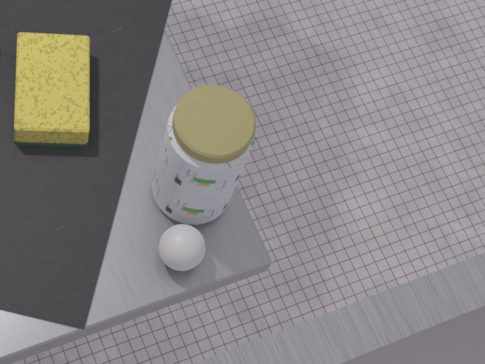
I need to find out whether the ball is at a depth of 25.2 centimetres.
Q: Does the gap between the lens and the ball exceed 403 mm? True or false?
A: true
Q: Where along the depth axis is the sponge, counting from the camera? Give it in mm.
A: about 1017 mm
